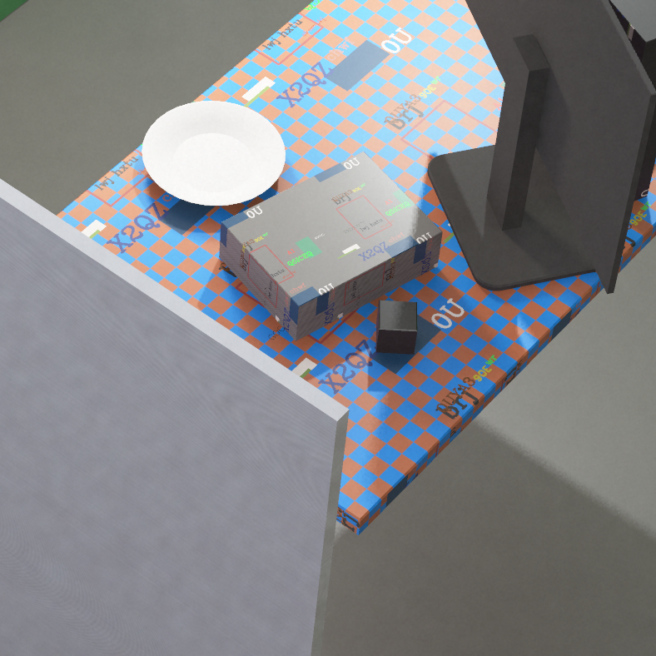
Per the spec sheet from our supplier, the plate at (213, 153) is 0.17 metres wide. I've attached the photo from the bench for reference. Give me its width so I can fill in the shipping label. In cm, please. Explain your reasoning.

Actual span = 17.0 cm (from the question)
There's nothing to calculate: the width is 17.0 cm.
